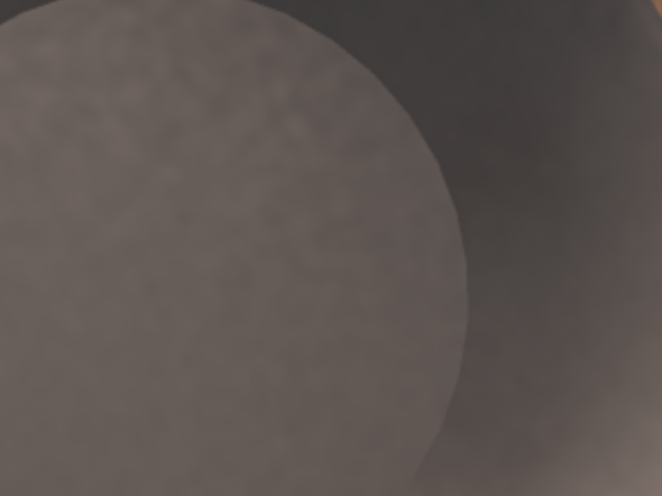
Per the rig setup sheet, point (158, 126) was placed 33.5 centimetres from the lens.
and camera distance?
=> 33.5 centimetres
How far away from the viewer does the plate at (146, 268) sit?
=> 33.3 centimetres
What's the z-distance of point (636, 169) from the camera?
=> 32.5 centimetres
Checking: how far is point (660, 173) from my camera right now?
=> 32.4 centimetres
